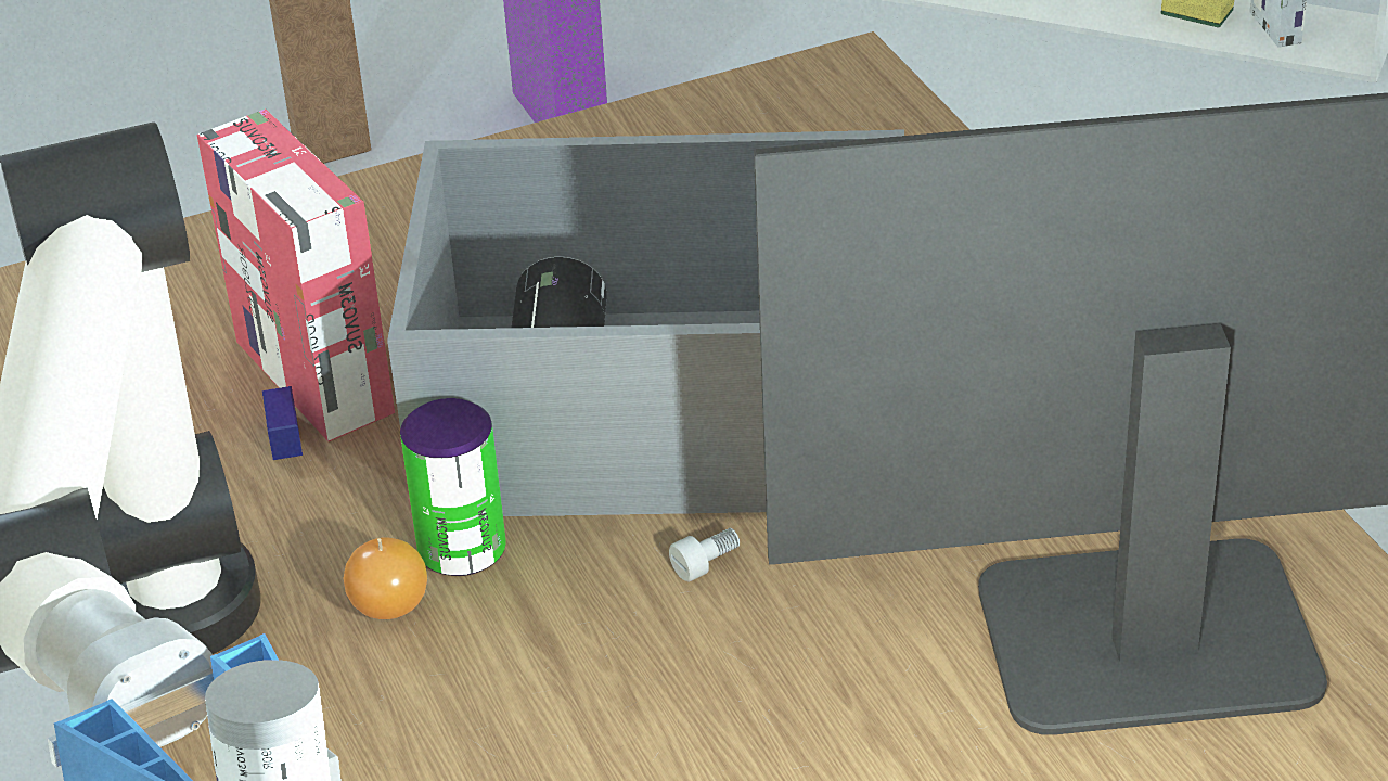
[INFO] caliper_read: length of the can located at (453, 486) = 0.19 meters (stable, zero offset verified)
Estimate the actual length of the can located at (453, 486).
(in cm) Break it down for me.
Physical span ≈ 19.0 cm (as stated)
There's nothing to calculate: the length is 19.0 cm.
